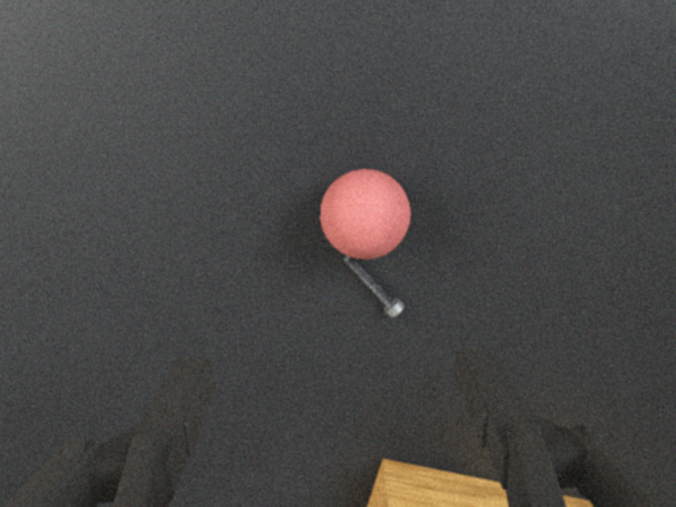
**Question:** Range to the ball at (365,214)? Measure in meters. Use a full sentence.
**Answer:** In camera coordinates, the ball at (365,214) has a depth of 0.209 metres.

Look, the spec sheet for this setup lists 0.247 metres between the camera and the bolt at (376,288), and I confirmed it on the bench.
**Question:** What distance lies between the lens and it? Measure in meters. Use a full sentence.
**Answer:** The bolt at (376,288) has a depth from the camera of 0.247 metres.

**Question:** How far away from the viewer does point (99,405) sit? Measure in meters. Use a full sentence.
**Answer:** The z-distance from the camera to point (99,405) is 0.271 metres.

